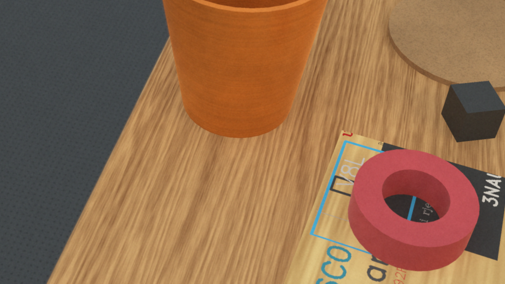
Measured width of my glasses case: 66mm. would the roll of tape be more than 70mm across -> no
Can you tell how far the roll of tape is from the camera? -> 340mm
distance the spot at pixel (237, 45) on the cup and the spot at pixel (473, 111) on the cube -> 137mm
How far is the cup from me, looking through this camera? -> 351mm
